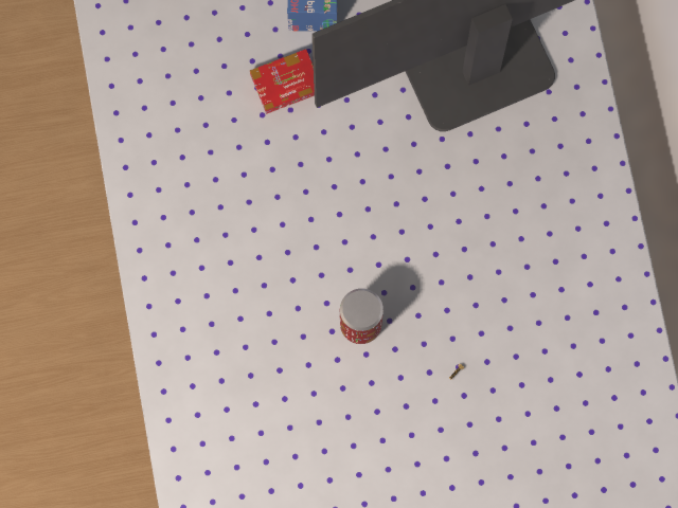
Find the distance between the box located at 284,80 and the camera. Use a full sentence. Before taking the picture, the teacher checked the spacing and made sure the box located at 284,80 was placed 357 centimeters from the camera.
The camera is separated from the box located at 284,80 by 357 centimeters.
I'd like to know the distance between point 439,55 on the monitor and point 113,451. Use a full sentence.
Between point 439,55 on the monitor and point 113,451, the distance is 108 centimeters.
